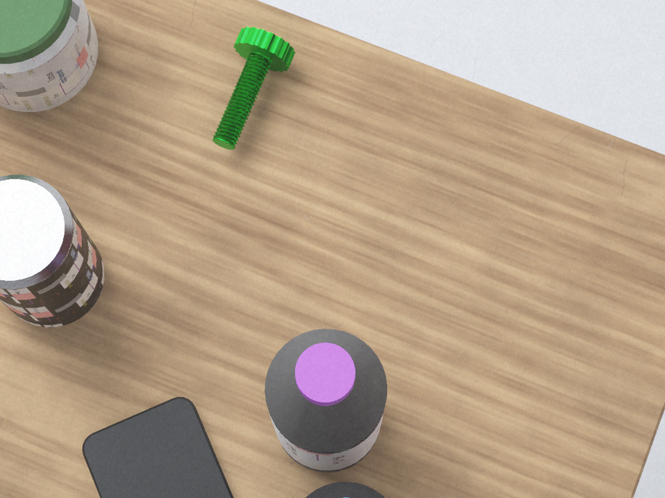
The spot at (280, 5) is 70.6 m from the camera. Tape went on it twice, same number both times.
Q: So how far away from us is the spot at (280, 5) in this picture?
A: It looks closer to 70.6 inches, so I'd double-check that 70.6 m.
